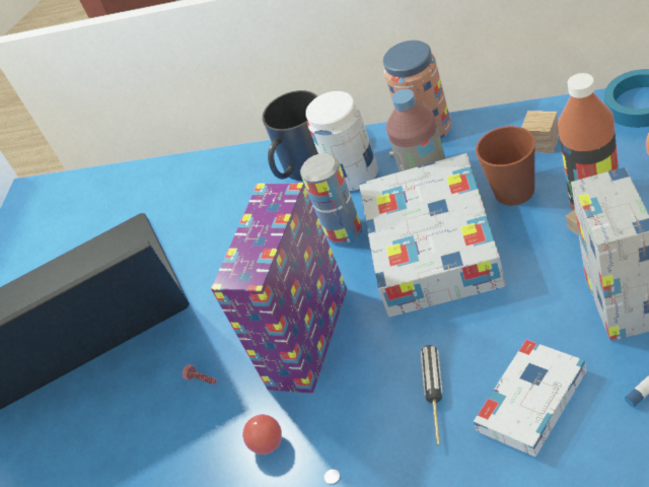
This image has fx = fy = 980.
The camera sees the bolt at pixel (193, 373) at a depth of 128.8 centimetres.
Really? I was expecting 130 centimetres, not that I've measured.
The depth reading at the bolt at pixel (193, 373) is 128.8 centimetres.
